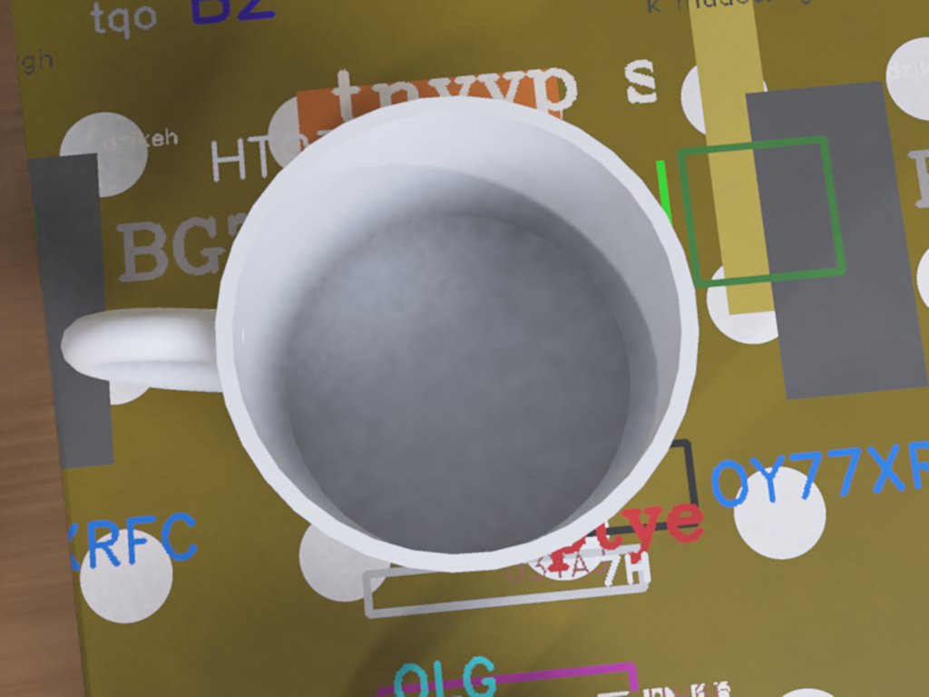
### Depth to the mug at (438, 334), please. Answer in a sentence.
In camera coordinates, the mug at (438, 334) has a depth of 31.3 centimeters.

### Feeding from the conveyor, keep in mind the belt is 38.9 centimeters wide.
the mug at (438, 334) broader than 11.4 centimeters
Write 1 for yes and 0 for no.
0

